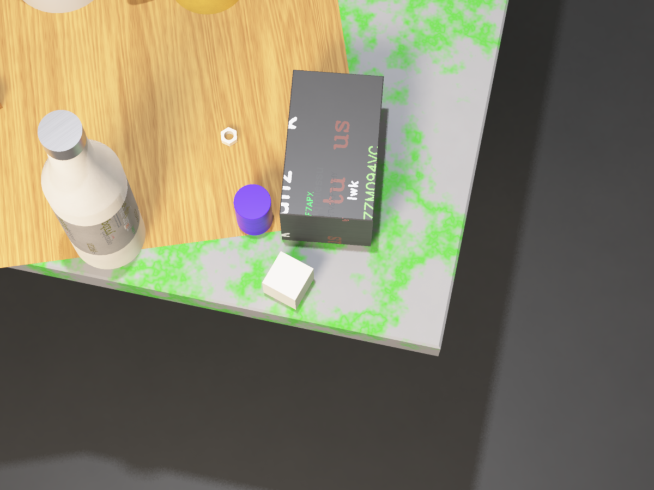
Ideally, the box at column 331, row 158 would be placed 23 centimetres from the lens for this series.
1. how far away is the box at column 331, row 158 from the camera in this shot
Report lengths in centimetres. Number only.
116
